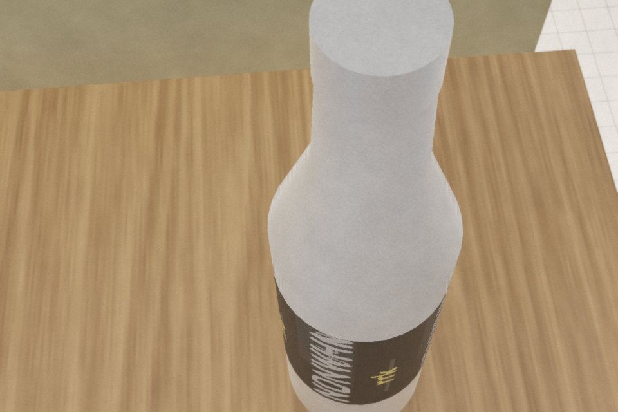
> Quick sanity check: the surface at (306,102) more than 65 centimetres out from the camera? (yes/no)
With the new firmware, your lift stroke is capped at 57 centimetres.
no
